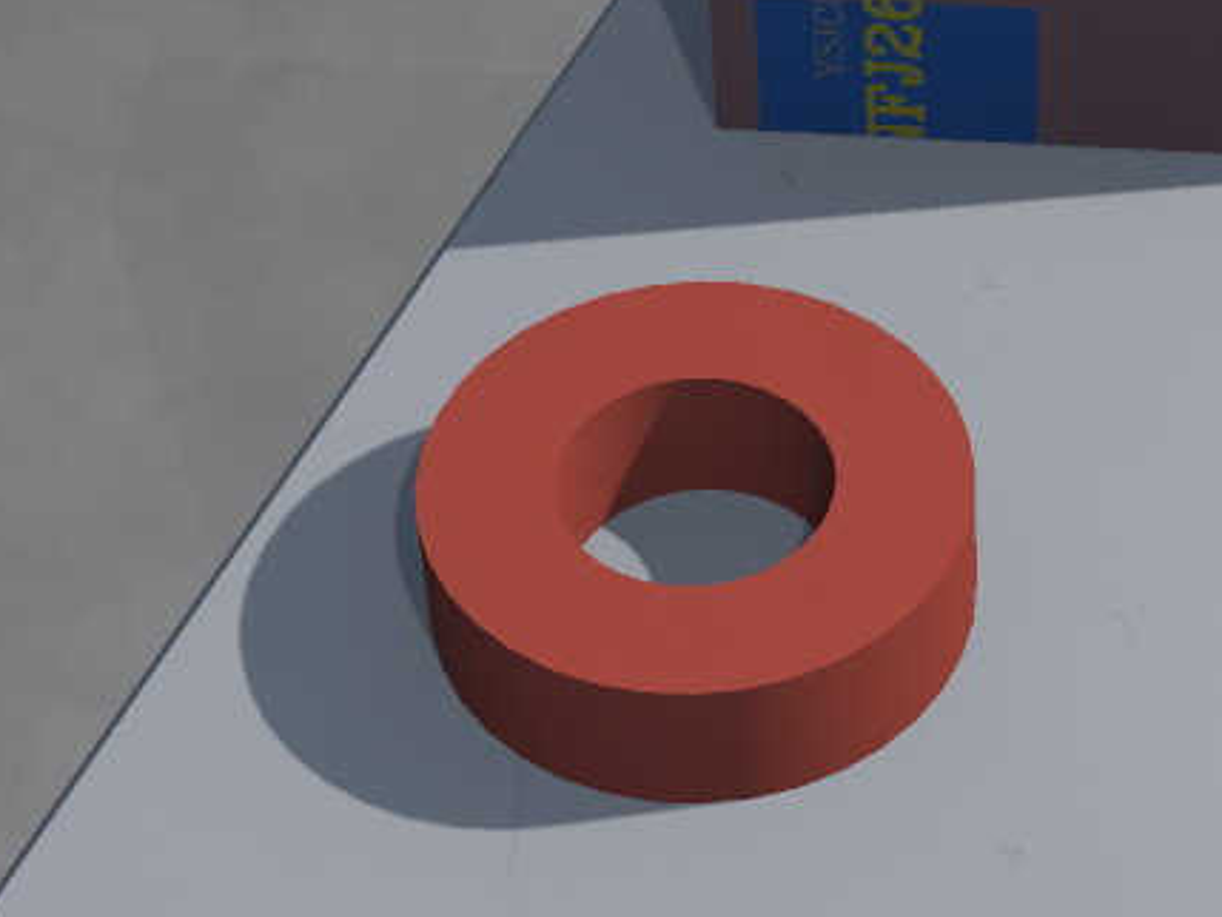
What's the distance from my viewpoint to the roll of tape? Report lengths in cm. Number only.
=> 56
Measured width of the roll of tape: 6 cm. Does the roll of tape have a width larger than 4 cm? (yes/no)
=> Yes
